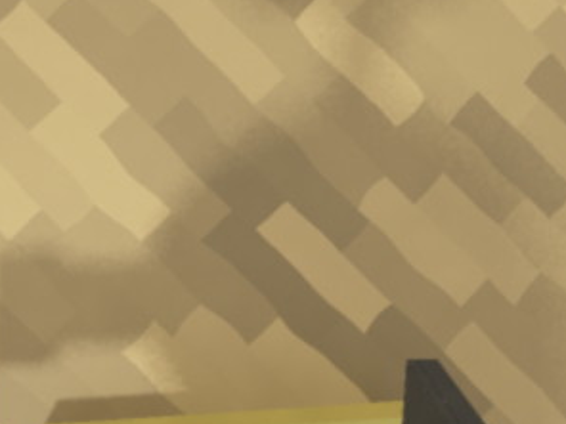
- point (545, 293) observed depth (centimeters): 23.4
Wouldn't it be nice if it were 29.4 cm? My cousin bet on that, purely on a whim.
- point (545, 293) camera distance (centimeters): 23.4
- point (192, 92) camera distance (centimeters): 21.9
